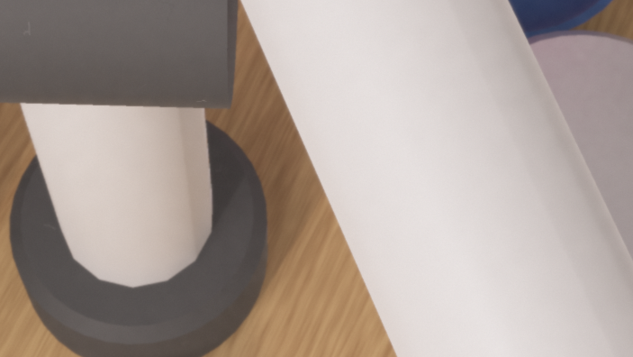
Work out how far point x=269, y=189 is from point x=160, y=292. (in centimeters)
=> 6.6
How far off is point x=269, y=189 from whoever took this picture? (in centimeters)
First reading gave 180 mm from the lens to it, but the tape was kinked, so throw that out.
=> 49.1
